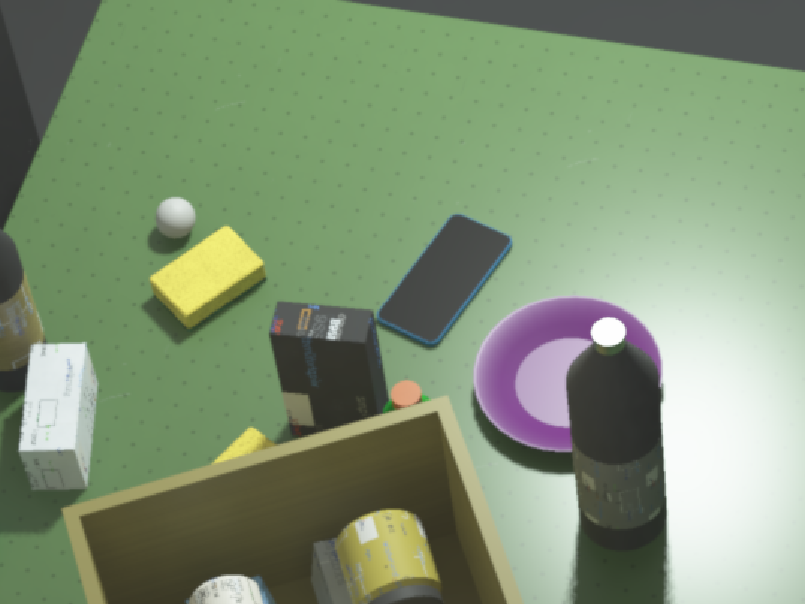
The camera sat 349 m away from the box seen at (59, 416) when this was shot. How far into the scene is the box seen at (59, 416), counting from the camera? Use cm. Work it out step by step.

349 m can't be right, so I'll go by the picture.
Real size ≈ 7.3 cm
Edges: (24, 413), (93, 420)
Apparent size = √((93 - 24)² + (420 - 413)²) = 69 px
Focal length ≈ 3430 px
Depth = focal length × real size / apparent size = 3430 × 7.3 / 69 = 362.9 cm
